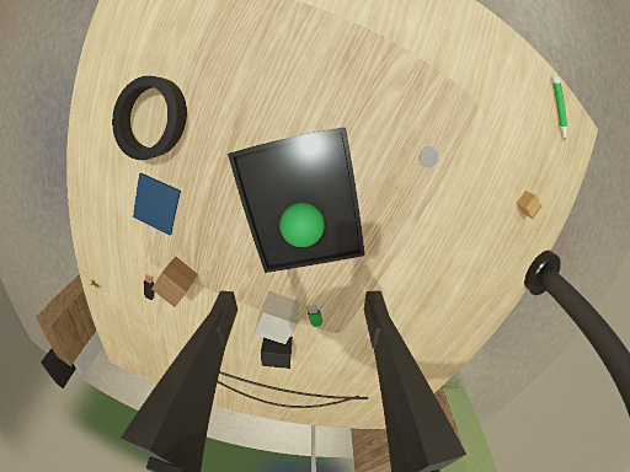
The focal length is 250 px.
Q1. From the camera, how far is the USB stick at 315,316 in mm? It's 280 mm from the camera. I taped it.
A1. 280

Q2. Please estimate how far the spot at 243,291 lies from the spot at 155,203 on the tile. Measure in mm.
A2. 139

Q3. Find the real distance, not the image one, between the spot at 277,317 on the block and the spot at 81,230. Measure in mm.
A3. 302

